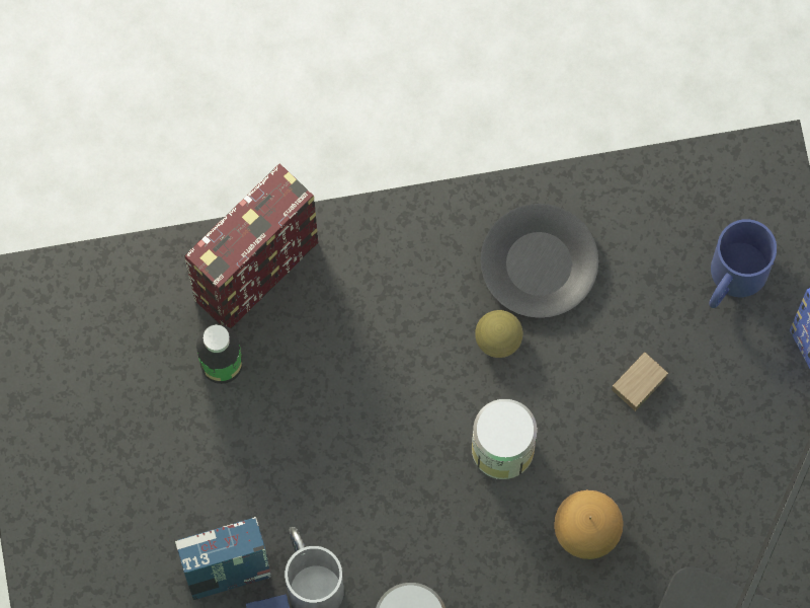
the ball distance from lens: 4.23m
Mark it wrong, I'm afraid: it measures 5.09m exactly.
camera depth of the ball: 5.09m
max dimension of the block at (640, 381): 0.07m
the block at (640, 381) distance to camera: 5.11m
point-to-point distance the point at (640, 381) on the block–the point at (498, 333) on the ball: 0.22m
